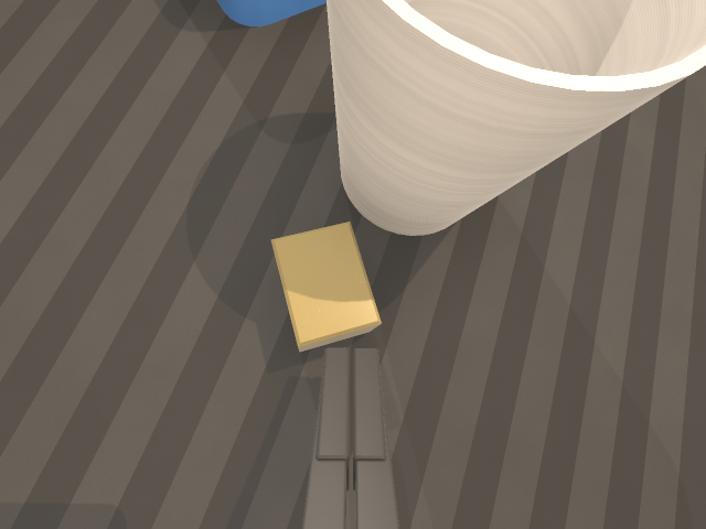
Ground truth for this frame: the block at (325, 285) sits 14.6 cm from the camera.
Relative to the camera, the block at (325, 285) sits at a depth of 14.6 cm.
